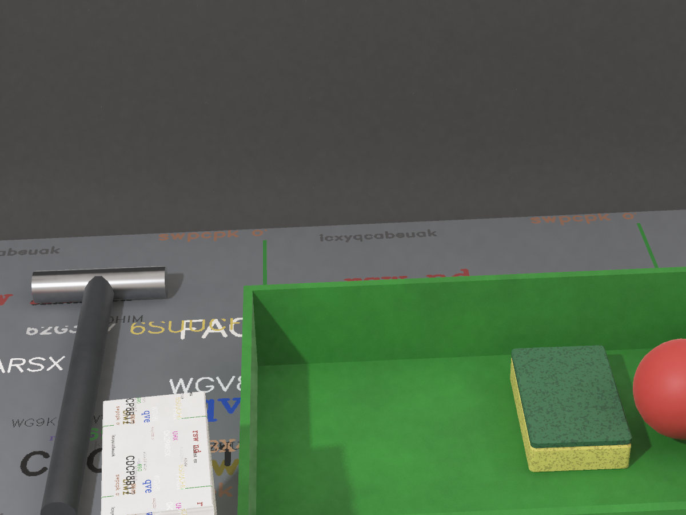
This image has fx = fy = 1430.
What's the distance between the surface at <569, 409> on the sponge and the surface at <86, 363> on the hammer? 36 cm
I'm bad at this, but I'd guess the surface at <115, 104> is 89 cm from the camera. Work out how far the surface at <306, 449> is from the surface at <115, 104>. 42 cm
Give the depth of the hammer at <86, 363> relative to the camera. 109 cm
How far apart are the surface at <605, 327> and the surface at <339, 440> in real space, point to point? 23 cm
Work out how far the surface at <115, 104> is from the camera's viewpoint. 130 cm
